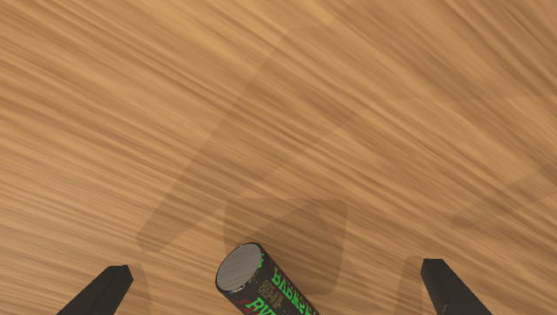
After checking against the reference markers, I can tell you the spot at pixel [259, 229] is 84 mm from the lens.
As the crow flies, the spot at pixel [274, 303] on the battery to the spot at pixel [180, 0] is 72 mm.
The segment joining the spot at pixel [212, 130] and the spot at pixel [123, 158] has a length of 22 mm.
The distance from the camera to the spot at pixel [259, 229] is 84 mm.
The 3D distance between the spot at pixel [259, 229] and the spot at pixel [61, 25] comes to 62 mm.
